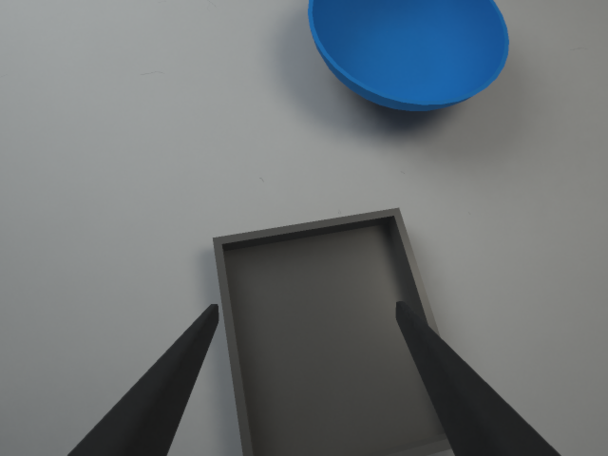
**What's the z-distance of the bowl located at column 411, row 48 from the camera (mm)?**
304 mm

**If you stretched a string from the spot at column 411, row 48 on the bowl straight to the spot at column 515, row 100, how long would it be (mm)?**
88 mm

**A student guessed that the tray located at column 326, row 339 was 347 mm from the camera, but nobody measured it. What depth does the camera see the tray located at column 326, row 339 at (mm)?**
220 mm

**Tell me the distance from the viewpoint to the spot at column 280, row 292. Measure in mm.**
228 mm

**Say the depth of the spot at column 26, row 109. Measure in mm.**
257 mm

